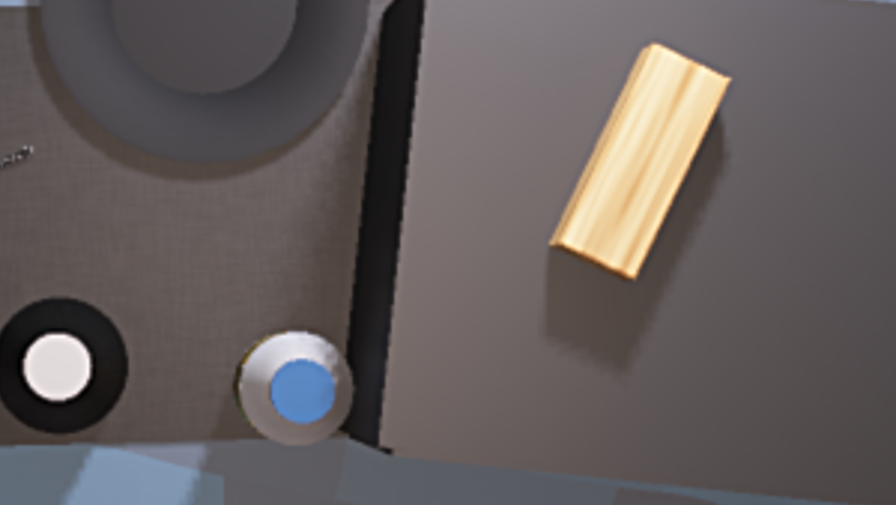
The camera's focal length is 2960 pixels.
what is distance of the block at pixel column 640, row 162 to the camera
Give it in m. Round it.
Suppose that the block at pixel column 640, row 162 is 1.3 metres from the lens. 1.3 metres.
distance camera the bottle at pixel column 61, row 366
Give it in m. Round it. 1.4 metres.
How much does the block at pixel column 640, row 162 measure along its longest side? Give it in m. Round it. 0.1 metres.
